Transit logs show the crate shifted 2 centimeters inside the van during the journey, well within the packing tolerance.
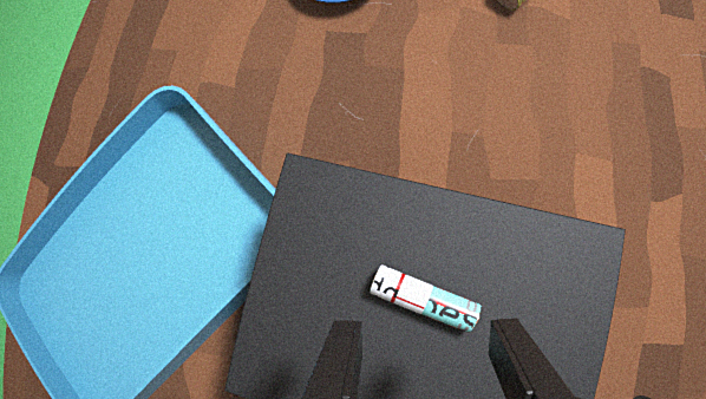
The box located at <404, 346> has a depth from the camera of 21 centimeters.
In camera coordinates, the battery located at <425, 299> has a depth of 20 centimeters.
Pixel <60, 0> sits 122 centimeters from the camera.
